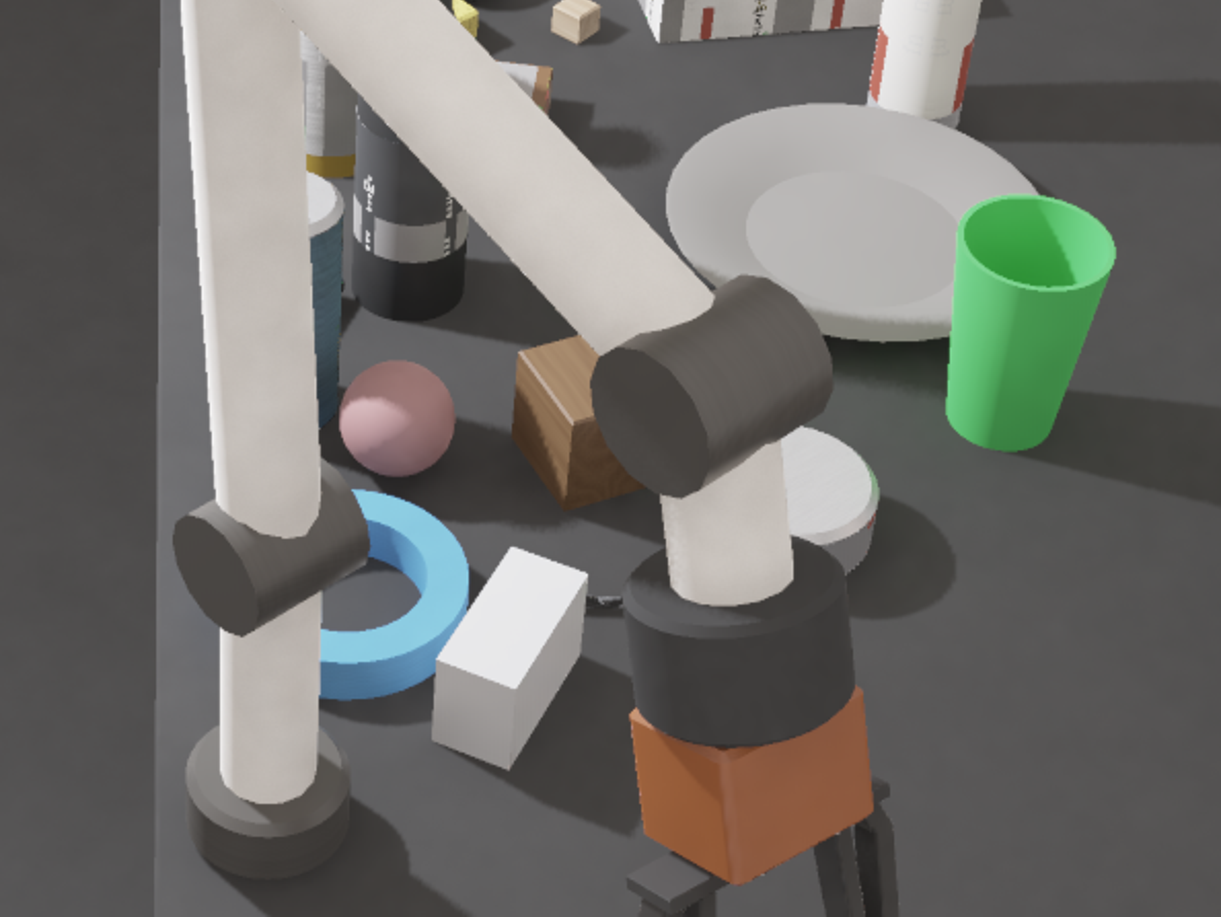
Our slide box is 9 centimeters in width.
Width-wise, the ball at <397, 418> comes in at 5 centimeters.
